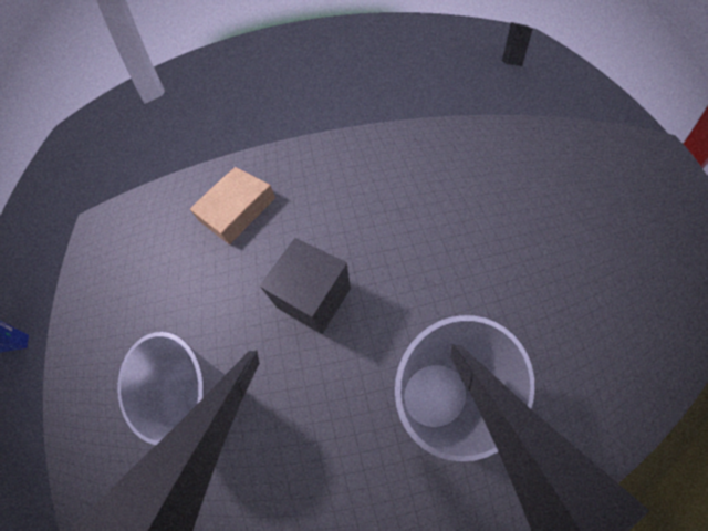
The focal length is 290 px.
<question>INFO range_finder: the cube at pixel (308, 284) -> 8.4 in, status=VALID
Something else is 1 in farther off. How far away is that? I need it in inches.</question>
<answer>9.4</answer>
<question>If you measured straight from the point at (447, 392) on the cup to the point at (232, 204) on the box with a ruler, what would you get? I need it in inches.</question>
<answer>11</answer>
